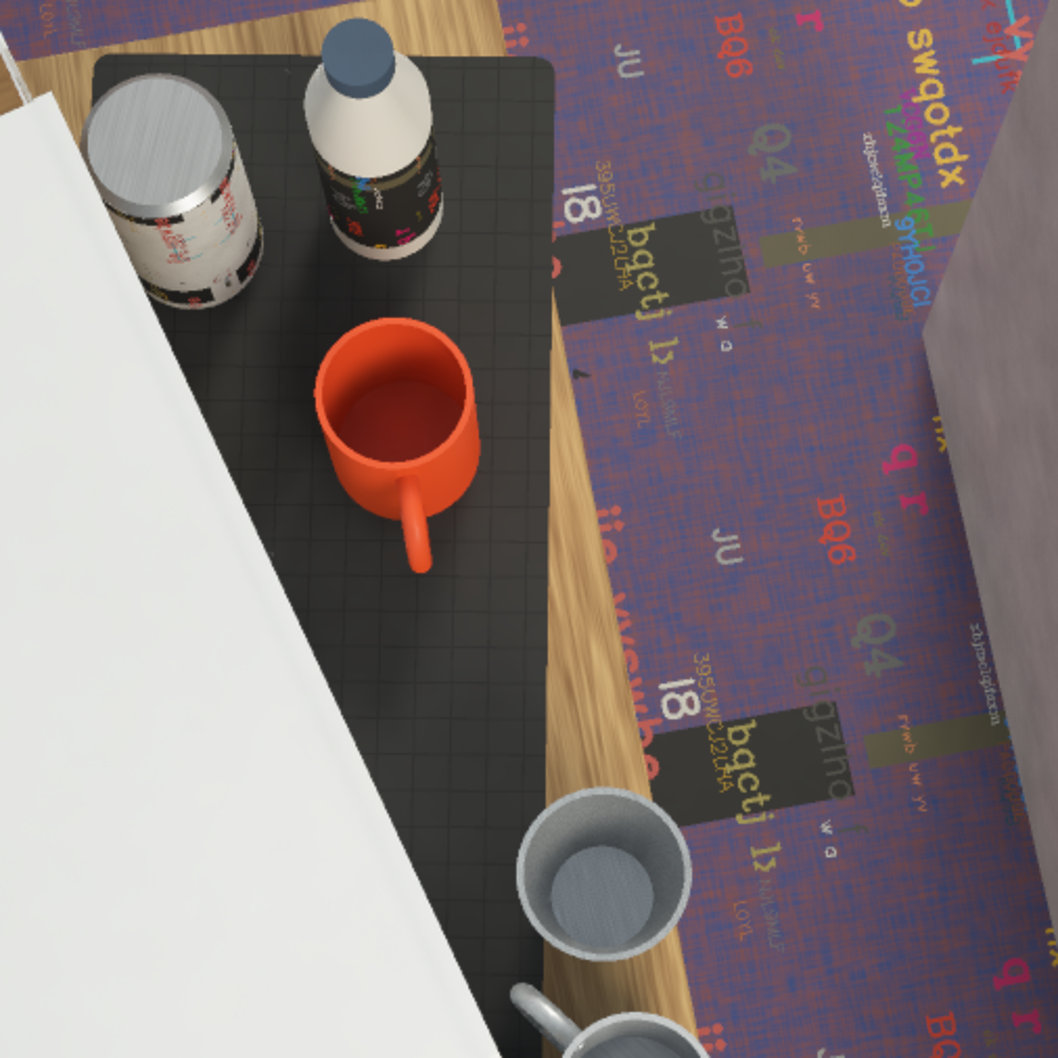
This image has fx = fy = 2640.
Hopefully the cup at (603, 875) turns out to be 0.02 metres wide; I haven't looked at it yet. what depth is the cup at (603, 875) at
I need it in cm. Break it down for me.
Actual size ≈ 7.5 cm
Edge pixels: (517, 875), (691, 875)
Size in pixels = 691 - 517 = 174 px
Depth = focal length * actual size / size in pixels = 2640 * 7.5 / 174 = 113.8 cm
